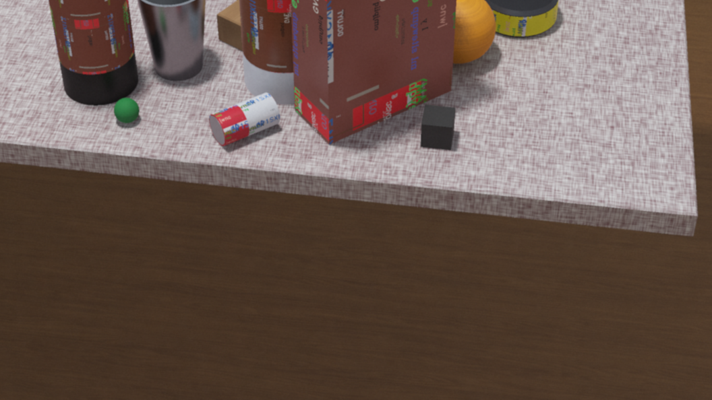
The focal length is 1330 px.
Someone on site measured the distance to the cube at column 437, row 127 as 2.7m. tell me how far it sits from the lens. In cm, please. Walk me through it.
Depth = 270.0 cm (given)
So the depth is 270.0 cm.
